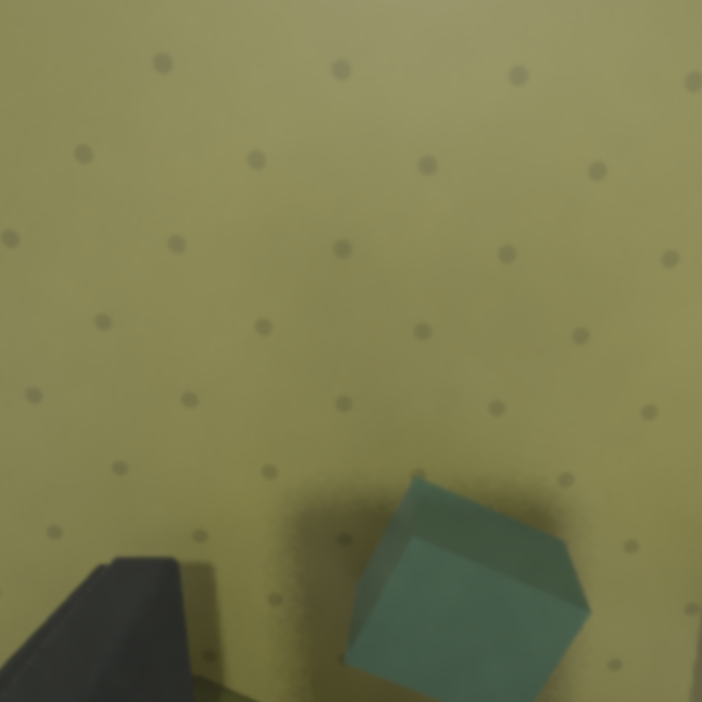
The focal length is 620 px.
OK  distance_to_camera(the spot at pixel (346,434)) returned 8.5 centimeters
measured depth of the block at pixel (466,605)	7.2 centimeters
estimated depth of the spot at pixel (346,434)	8.5 centimeters
